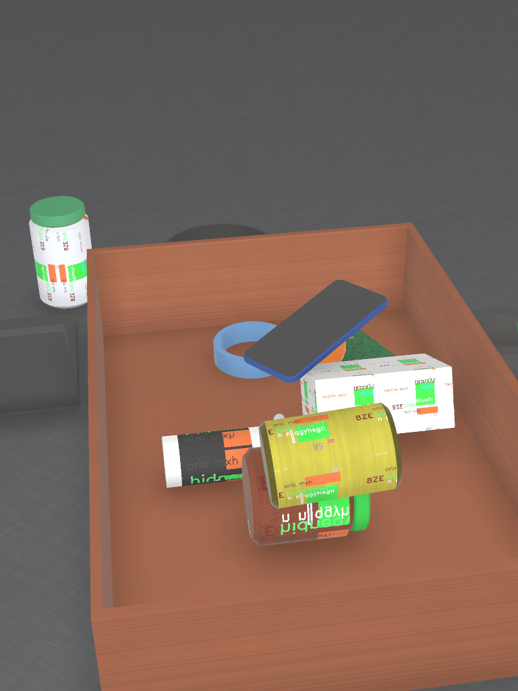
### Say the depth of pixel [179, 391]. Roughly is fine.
117 centimeters.

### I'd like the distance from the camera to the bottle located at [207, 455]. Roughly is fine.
100 centimeters.

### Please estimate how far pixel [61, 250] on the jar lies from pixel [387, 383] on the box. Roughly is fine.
50 centimeters.

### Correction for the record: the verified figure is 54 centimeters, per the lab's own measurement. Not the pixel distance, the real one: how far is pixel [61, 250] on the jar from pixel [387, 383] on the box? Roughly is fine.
54 centimeters.

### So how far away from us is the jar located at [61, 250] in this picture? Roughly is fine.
142 centimeters.

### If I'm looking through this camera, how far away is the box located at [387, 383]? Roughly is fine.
111 centimeters.

